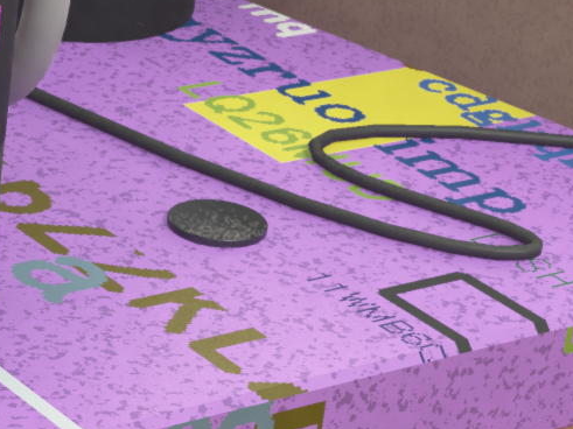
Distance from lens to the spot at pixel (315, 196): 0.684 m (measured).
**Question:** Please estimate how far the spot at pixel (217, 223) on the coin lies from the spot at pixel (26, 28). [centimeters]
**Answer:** It comes to 6.5cm.

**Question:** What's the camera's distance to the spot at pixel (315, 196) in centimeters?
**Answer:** It's 68.4cm, as stated.

